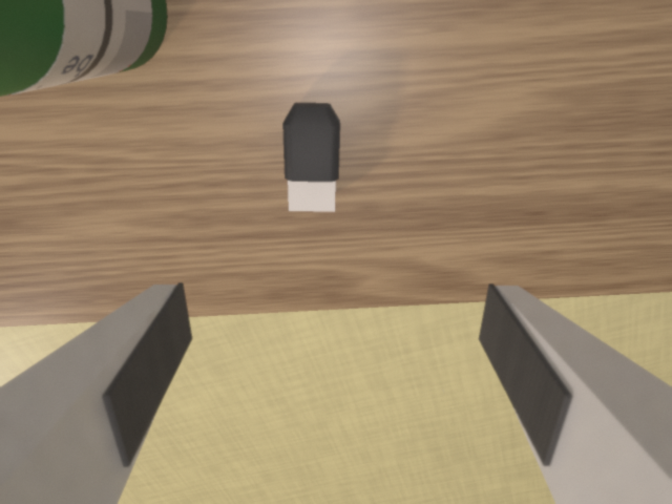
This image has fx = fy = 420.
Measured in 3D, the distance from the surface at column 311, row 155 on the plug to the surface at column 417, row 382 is 14.4 centimetres.
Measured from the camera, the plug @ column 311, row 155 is 15.4 centimetres away.
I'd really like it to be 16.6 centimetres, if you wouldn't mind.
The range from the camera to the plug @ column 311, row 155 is 15.4 centimetres.
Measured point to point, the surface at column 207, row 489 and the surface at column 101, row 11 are 27.8 centimetres apart.
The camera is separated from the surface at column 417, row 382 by 23.2 centimetres.
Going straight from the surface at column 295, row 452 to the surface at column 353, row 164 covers 18.5 centimetres.
